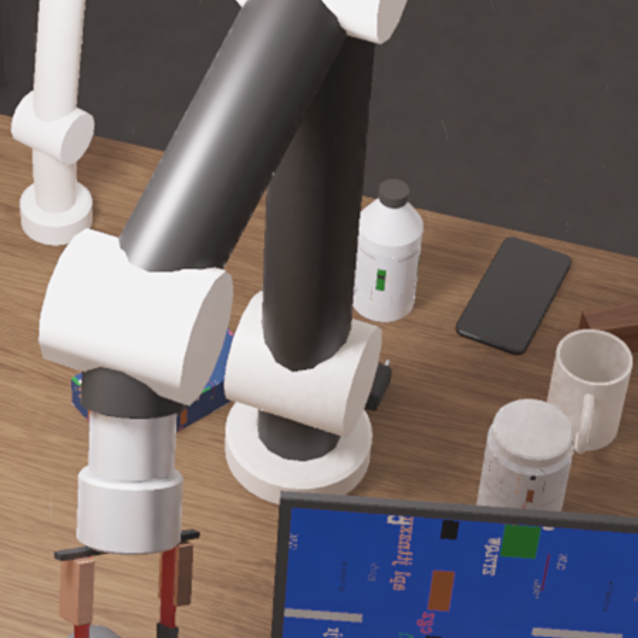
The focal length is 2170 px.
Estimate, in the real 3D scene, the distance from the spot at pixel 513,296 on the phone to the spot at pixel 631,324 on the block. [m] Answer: about 0.13 m
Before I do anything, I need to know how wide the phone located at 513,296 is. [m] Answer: about 0.08 m
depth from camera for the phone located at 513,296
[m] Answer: about 2.27 m
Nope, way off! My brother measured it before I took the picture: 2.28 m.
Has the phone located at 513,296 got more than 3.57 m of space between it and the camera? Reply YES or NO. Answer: NO
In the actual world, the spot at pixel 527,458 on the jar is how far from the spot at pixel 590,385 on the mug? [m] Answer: about 0.15 m
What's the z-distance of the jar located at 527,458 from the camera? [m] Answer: about 1.96 m
